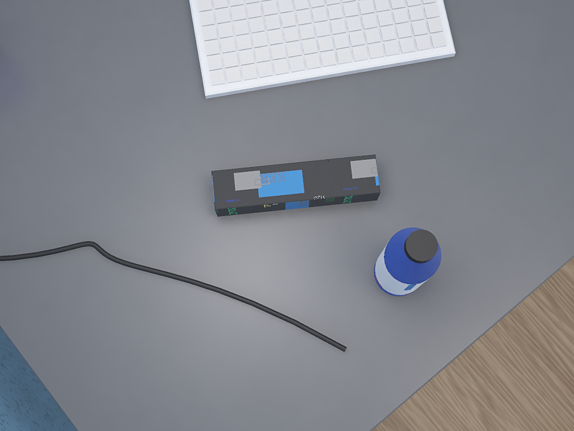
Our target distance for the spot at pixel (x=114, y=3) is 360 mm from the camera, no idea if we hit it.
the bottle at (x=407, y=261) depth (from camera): 805 mm
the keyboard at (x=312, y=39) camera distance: 1000 mm
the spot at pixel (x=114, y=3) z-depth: 1025 mm
